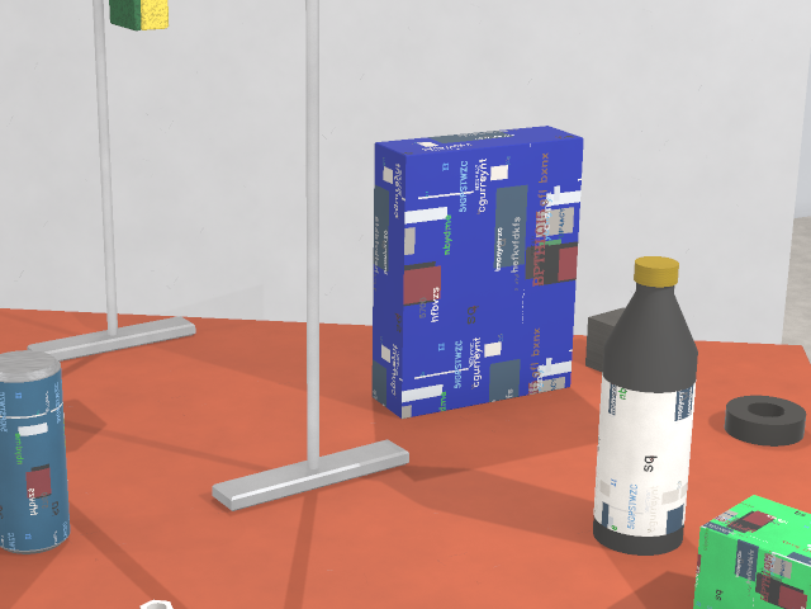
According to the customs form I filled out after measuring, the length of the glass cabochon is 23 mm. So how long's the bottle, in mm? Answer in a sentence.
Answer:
The longest visible dimension of the bottle is 211 mm.
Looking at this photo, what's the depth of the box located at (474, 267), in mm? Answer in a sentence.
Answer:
The camera depth at the box located at (474, 267) is 1303 mm.
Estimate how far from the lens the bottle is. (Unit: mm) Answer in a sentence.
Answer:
The camera depth at the bottle is 1051 mm.
